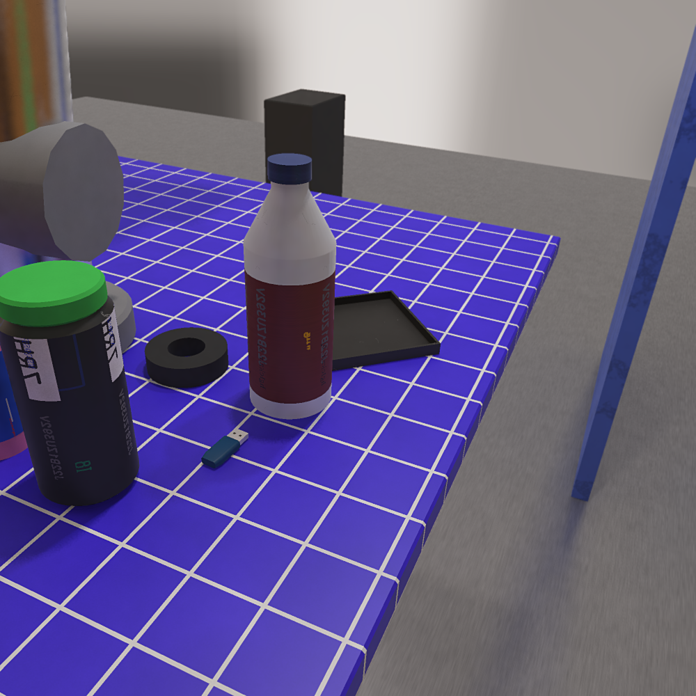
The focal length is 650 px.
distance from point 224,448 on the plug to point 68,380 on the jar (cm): 13.2
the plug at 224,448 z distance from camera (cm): 46.8
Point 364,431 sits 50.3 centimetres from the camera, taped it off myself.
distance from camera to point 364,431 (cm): 50.3
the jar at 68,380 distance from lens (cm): 37
